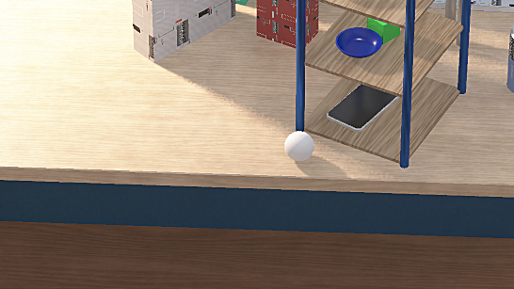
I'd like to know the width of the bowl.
Approx. 8 centimetres
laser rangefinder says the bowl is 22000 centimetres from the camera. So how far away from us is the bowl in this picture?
About 422 centimetres, going by the photo. Is 22000 centimetres a typo?
